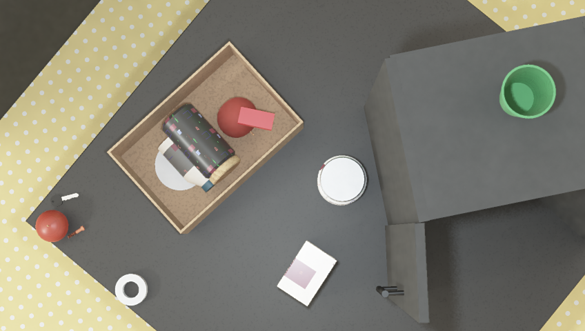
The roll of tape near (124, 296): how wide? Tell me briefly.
roughly 0.06 m

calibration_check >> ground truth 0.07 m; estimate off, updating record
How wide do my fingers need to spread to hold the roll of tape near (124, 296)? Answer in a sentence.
It's 0.07 m, as stated.

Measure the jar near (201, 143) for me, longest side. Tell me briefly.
0.18 m.

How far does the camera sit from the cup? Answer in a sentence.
The depth is 1.79 m.

